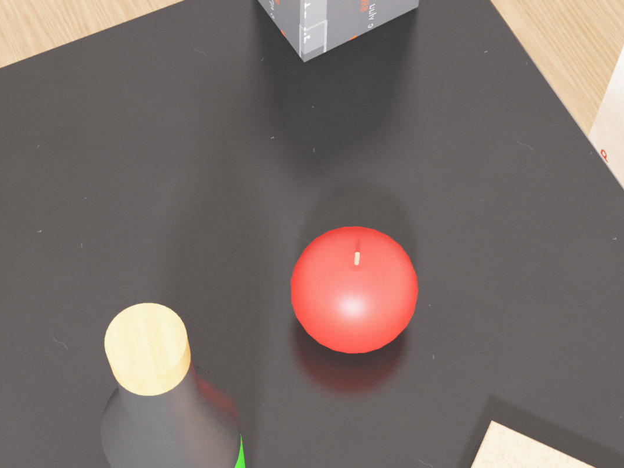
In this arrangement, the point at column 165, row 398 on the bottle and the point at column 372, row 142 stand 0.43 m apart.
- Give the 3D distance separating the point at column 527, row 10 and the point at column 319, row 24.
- 1.522 m
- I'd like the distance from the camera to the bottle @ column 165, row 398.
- 0.573 m
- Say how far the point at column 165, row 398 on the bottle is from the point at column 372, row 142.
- 0.43 m
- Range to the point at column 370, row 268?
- 0.81 m
